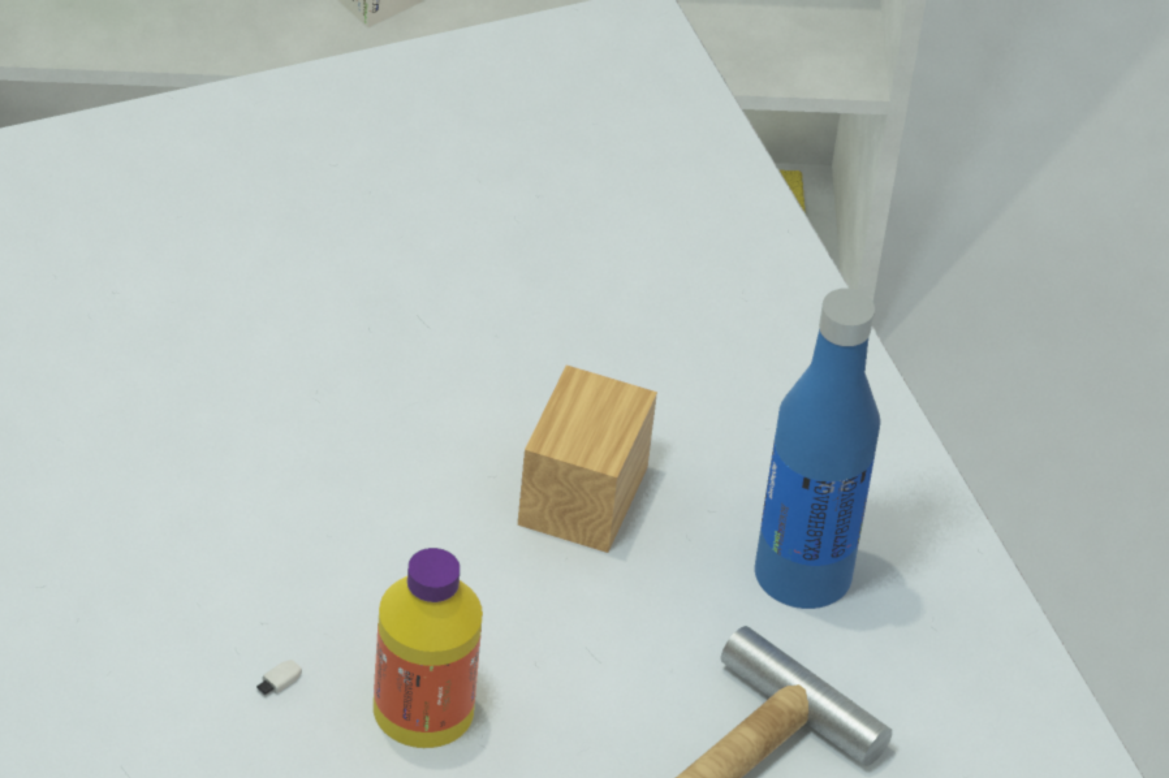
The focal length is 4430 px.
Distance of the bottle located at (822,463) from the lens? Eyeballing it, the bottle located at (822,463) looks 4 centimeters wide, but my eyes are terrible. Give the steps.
True size ~ 5.8 cm
Edges: (775, 440), (874, 456)
Size in pixels = sqrt((874 - 775)**2 + (456 - 440)**2) = 100 px
Depth = focal length * true size / size in pixels = 4430 * 5.8 / 100 = 256.9 cm
